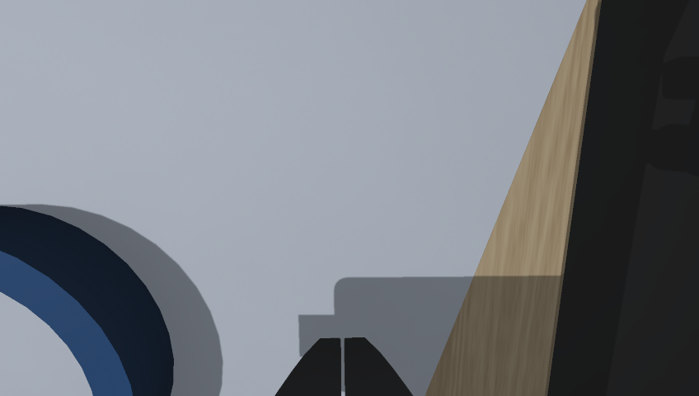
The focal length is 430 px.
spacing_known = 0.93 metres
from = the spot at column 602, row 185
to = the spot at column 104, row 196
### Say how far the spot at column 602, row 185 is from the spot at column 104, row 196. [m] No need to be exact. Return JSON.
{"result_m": 0.93}

